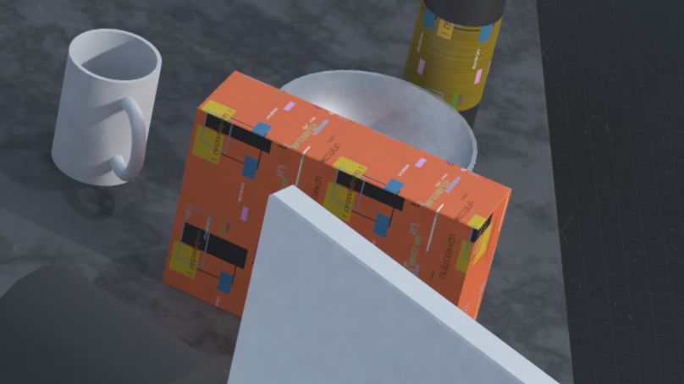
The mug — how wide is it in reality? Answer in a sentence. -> I'd estimate 7 centimetres.
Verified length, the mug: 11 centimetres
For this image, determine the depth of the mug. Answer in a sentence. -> That's 246 centimetres.
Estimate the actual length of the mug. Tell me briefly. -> 11 centimetres, as you mentioned.
